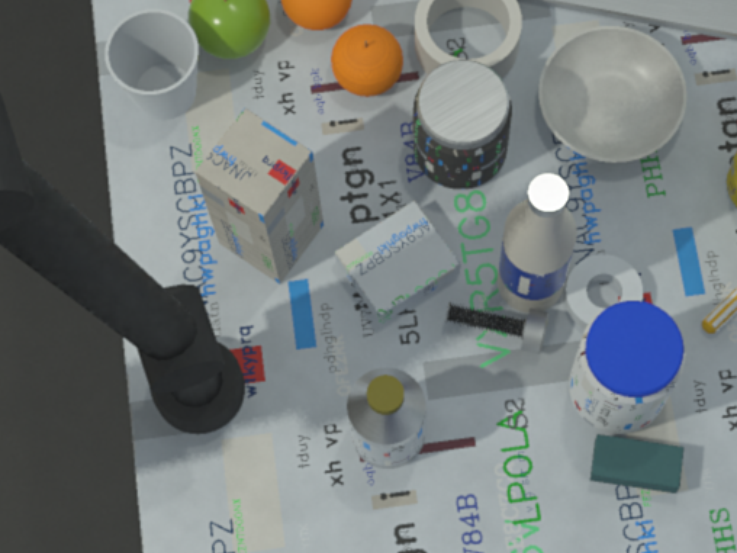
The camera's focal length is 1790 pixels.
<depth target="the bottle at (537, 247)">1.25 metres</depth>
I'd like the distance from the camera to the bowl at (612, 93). 1.43 metres
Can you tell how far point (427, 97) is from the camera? 1.33 metres
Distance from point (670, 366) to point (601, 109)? 0.27 metres
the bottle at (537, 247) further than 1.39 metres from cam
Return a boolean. False
